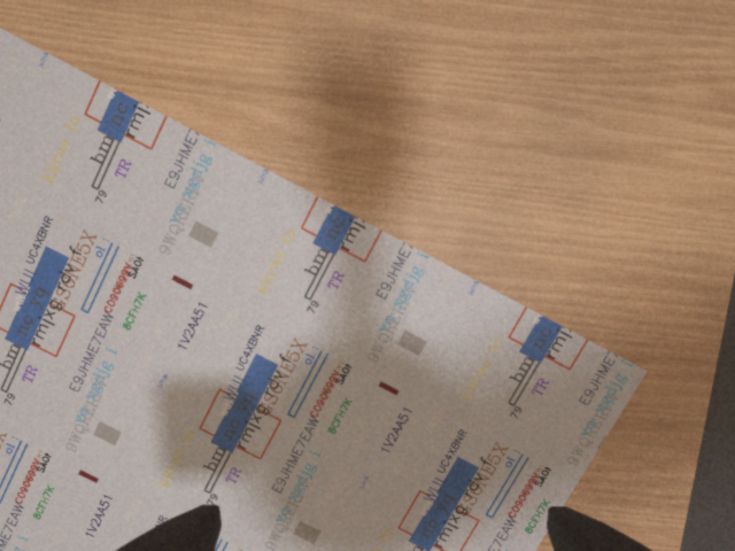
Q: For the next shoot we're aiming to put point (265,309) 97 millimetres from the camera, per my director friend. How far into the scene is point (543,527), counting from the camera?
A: ~190 millimetres.
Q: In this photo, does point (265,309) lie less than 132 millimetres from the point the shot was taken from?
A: No.
